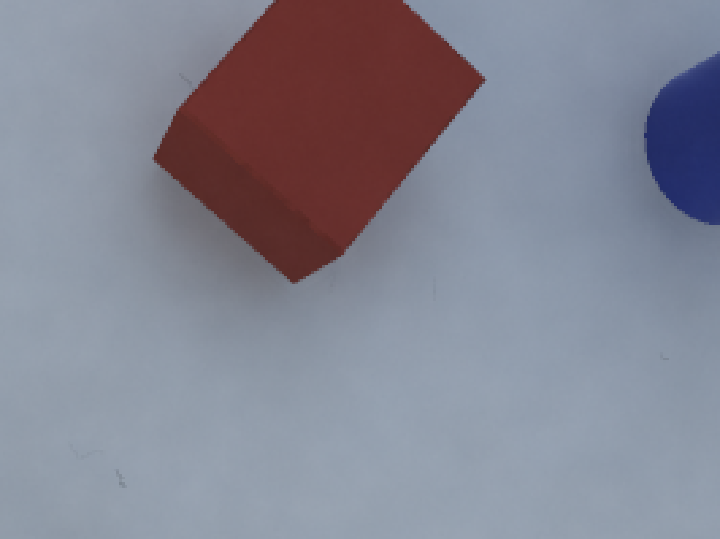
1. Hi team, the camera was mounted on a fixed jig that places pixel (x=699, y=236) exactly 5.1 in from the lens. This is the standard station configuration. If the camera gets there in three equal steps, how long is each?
1.7 in
